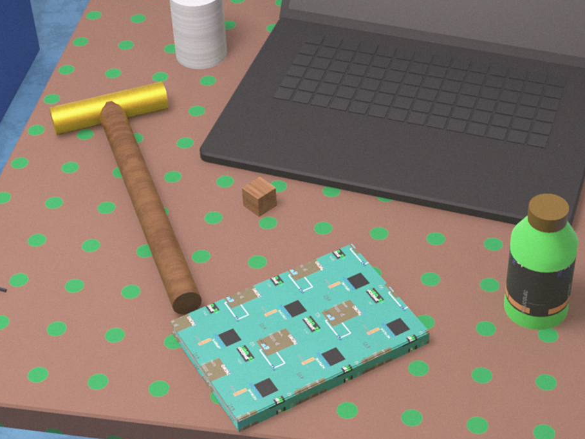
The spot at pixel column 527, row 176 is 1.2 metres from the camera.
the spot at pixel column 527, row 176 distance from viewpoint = 1.2 metres
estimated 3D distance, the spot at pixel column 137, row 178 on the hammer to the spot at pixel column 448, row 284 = 0.301 metres
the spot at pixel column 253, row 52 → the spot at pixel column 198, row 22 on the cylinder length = 0.083 metres
